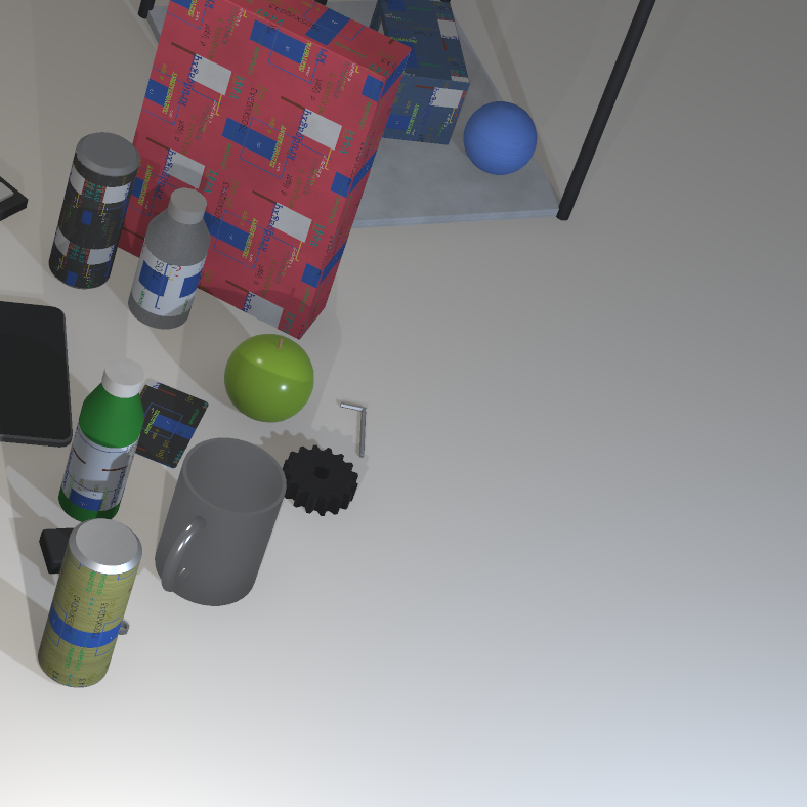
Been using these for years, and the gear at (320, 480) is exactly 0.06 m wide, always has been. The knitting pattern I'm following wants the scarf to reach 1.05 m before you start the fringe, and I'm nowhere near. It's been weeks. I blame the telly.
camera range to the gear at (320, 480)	2.47 m
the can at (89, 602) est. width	0.05 m
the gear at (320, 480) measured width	0.06 m
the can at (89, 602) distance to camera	2.21 m
